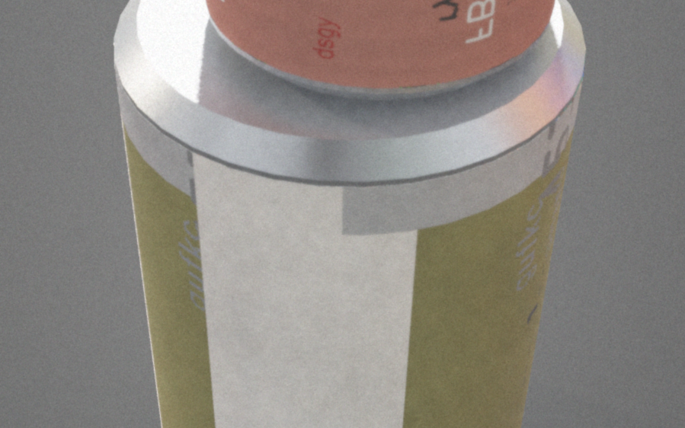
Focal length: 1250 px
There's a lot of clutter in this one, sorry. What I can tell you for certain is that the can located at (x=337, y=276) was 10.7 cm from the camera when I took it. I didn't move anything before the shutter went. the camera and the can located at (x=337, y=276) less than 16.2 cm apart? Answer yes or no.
yes
